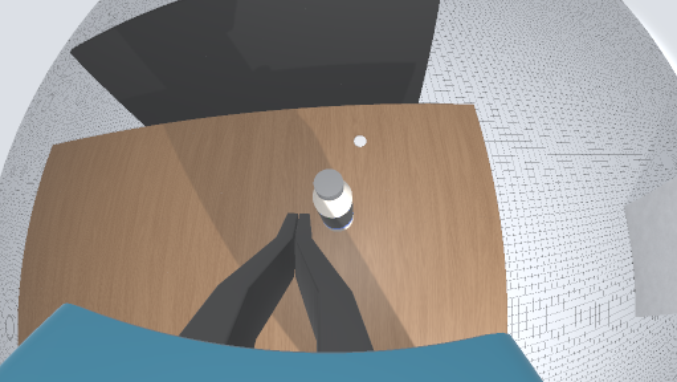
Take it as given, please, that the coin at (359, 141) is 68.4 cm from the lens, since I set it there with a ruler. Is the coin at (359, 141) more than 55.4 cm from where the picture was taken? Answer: Yes
